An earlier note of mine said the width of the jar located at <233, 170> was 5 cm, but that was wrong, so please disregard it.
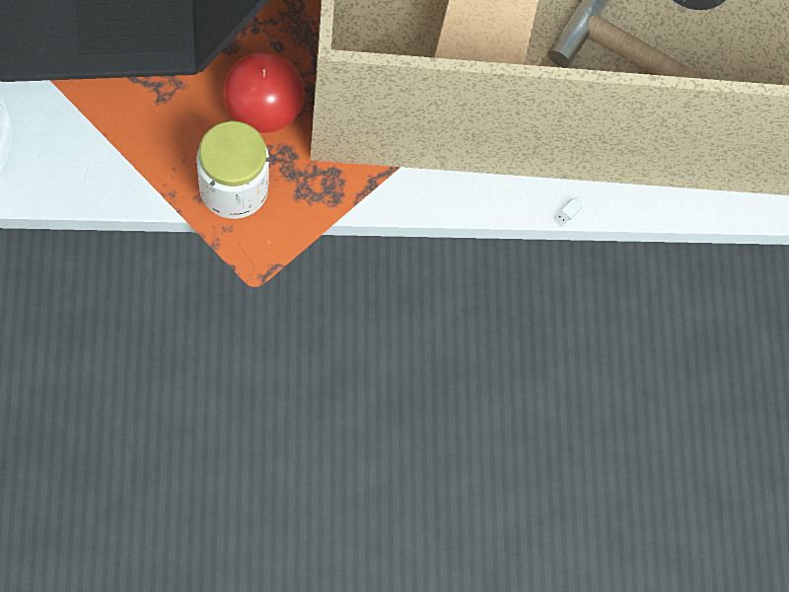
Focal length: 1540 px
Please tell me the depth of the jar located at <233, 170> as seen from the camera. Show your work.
True span: about 6.8 cm
Edge pixels: (197, 170), (267, 170)
Span in pixels = 267 - 197 = 70 px
Distance = focal length * true span / span in pixels = 1540 * 6.8 / 70 = 149.6 cm
